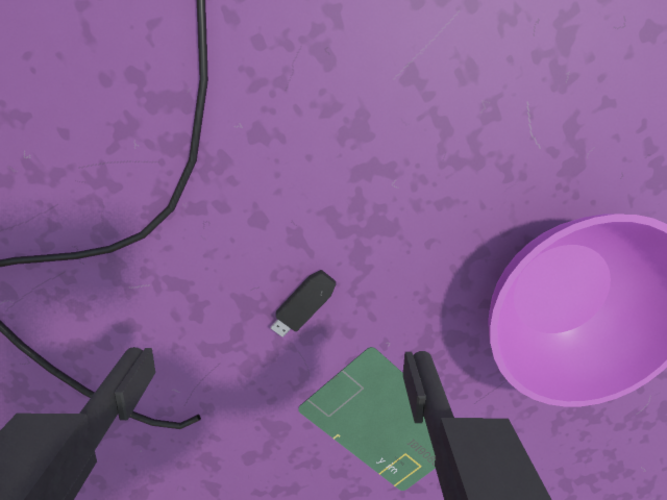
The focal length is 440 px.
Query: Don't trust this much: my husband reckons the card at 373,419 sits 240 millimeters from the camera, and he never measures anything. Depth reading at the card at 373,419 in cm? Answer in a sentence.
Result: It's roughly 23.3cm from the lens.
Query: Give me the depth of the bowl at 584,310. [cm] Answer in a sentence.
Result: The bowl at 584,310 sits about 21.3cm away.
